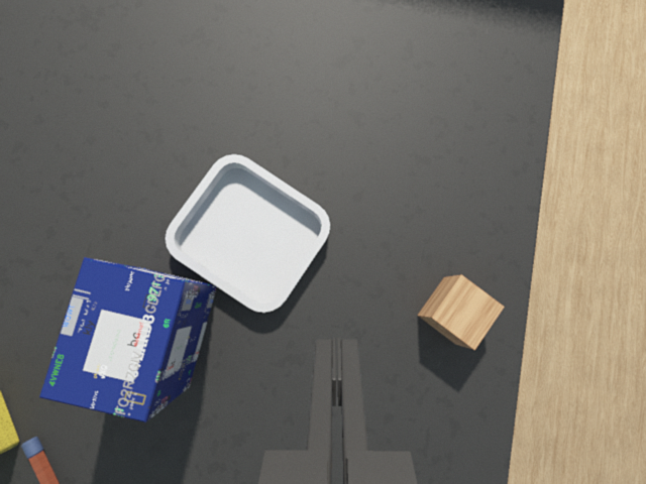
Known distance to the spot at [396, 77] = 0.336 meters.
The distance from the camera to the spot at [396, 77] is 0.336 meters.
